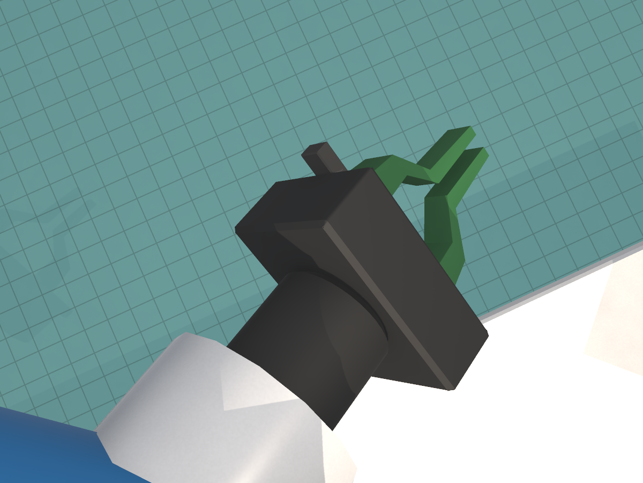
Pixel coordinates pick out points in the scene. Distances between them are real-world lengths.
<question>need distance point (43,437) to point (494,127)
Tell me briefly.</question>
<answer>Straight line: 1.024 metres.</answer>
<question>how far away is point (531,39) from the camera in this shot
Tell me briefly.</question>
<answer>About 1.154 metres from the camera.</answer>
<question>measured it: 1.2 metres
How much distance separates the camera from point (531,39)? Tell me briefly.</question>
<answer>Depth: 1.2 metres.</answer>
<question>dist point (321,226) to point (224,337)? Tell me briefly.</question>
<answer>I get 0.951 metres.</answer>
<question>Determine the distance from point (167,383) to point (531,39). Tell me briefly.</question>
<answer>1.11 metres</answer>
